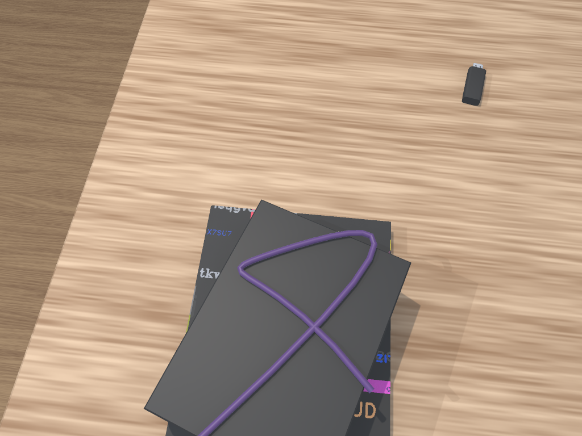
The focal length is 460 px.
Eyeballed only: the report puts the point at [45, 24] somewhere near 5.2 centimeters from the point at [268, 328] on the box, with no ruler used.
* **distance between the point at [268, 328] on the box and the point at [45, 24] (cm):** 154.3
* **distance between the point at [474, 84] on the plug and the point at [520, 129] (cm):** 5.1
